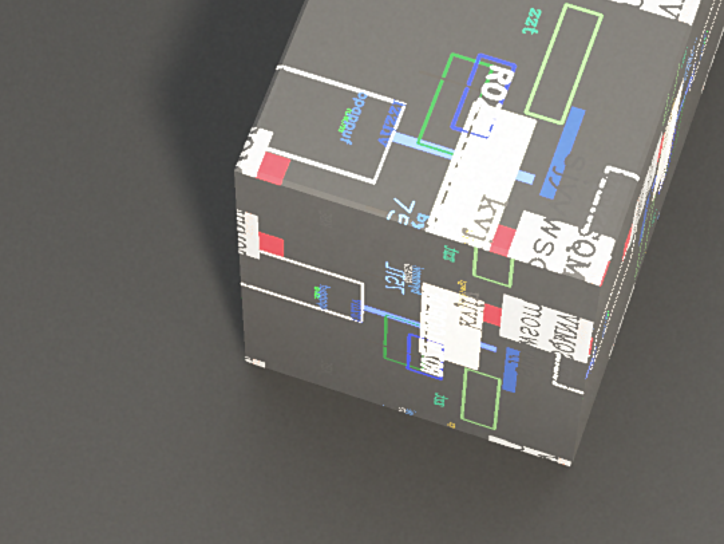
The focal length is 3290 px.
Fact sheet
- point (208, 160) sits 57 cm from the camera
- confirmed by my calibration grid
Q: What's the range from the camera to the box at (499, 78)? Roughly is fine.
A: About 50 cm.
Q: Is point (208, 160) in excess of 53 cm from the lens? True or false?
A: True.
